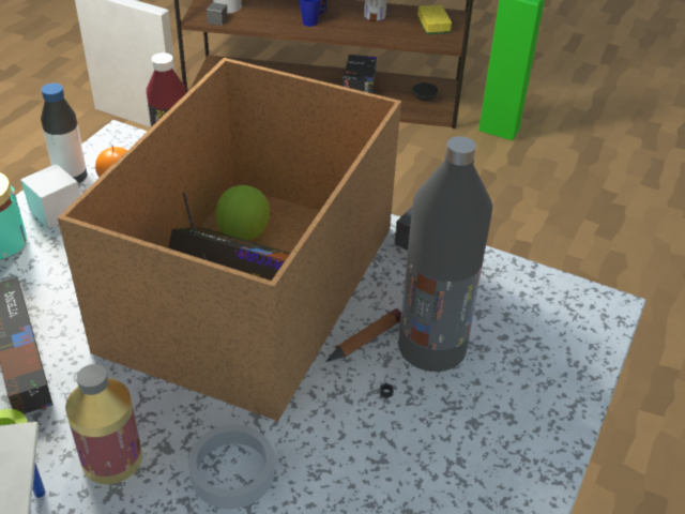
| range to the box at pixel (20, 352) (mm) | 1055 |
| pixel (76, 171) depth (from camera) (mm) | 1345 |
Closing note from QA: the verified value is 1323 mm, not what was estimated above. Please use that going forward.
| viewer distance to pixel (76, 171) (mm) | 1323 |
